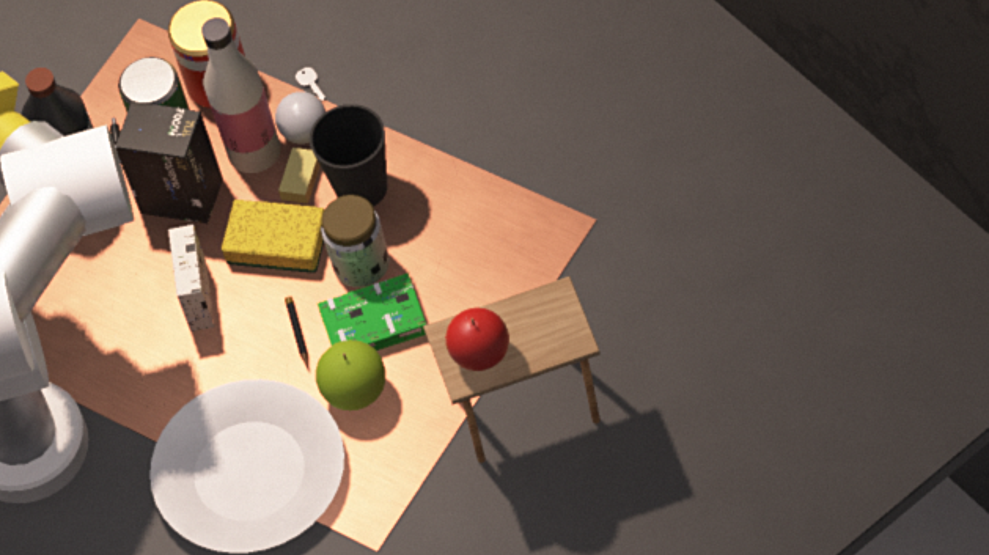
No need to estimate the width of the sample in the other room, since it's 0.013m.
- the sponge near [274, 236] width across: 0.07m.
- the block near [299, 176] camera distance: 3.94m.
